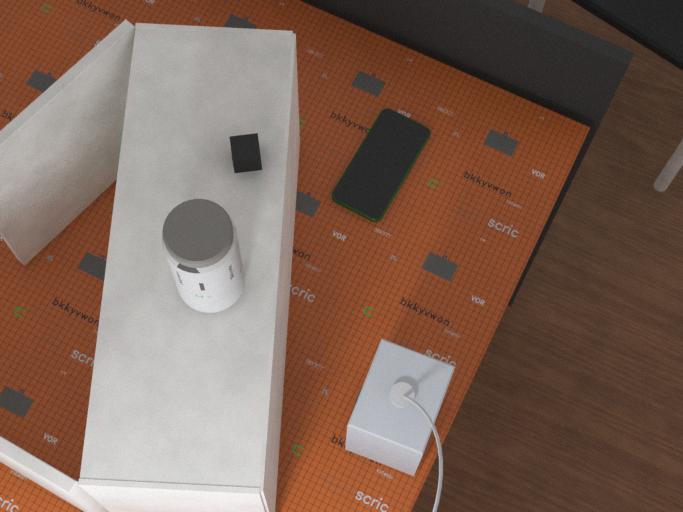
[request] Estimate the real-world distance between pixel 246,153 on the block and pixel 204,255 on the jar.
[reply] Estimated: 7.8 inches.
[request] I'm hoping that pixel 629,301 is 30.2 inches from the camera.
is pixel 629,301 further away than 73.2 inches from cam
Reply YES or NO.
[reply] YES
